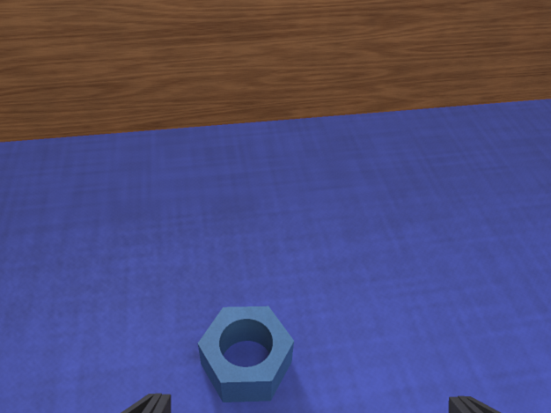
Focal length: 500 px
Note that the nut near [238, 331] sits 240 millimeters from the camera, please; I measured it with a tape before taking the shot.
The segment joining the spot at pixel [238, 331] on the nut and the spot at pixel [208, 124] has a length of 655 millimeters.
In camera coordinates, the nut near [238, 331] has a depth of 240 millimeters.
